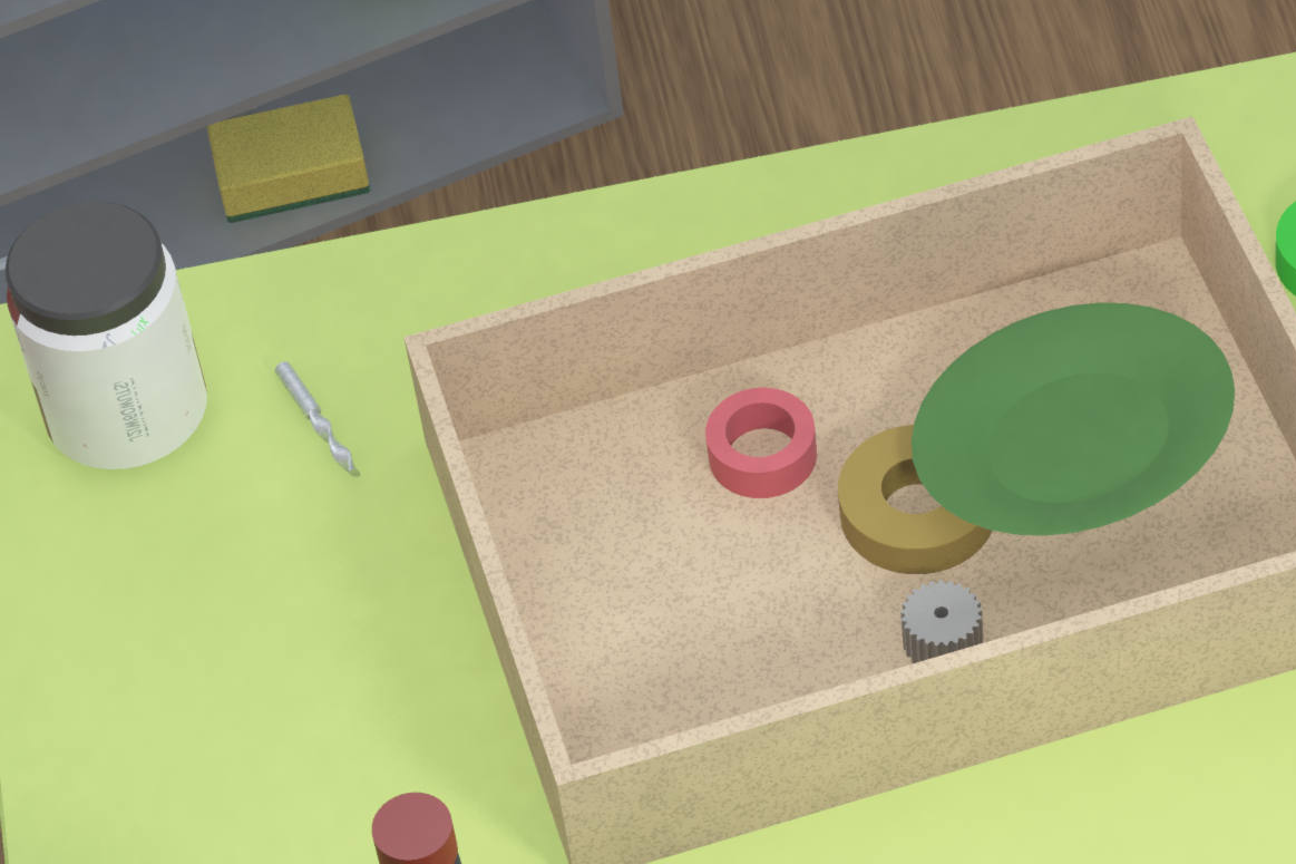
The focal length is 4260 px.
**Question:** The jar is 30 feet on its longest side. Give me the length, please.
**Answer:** That 30 feet doesn't fit this picture. I'd estimate 0.4 feet.

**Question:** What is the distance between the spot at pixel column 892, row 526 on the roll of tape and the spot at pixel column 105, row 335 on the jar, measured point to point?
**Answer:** Approximately 1.2 feet.

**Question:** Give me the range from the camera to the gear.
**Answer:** Approximately 6.1 feet.

